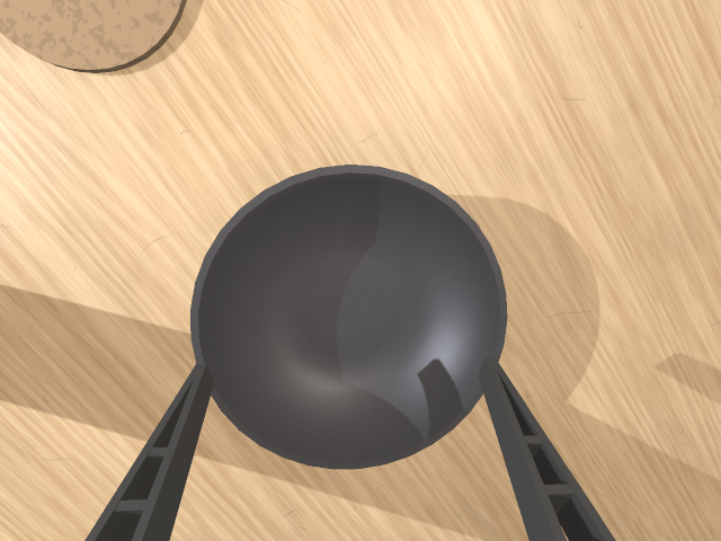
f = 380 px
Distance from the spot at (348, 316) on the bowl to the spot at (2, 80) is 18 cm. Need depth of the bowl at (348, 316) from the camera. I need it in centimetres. 18.7 cm
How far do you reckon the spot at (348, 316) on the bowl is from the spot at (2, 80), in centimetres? 18 cm
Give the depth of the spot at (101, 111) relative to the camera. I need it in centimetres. 16.4 cm
